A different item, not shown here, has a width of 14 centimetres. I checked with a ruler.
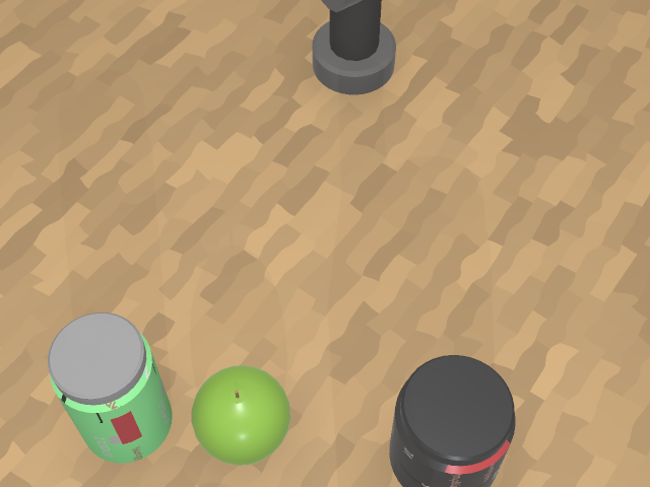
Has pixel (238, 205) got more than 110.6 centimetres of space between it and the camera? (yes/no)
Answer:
No.
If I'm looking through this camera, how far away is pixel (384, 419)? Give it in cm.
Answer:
Approximately 79.7 centimetres.
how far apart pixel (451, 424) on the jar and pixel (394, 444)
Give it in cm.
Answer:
Approximately 6.5 centimetres.
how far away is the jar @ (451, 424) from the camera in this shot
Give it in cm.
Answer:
Approximately 68.3 centimetres.
